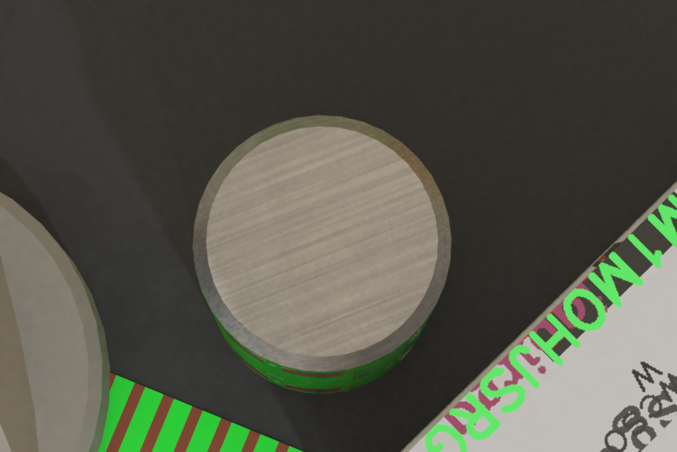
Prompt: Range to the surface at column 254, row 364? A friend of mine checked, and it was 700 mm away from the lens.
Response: 700 mm

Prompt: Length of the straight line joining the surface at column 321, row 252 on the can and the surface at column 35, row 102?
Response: 160 mm

